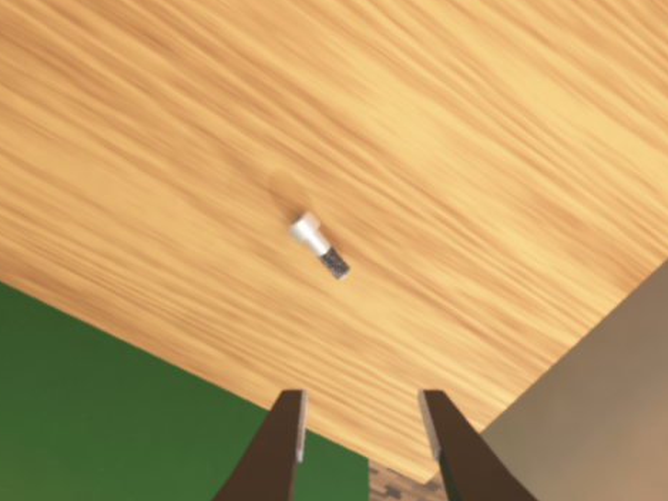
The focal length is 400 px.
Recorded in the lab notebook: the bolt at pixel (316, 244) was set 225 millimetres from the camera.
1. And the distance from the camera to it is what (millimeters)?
225 millimetres
